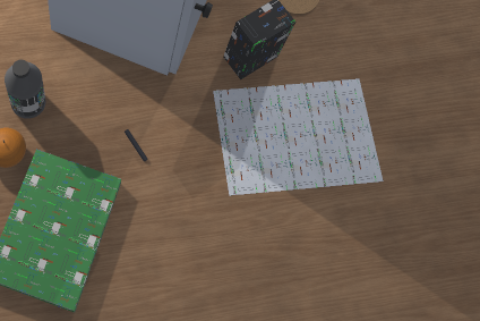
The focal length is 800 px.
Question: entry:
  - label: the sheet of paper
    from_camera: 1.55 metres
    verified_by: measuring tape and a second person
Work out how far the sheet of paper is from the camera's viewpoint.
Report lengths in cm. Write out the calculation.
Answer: Depth ≈ 155.0 cm, as given
No estimate is needed, so the answer is 155.0 cm.
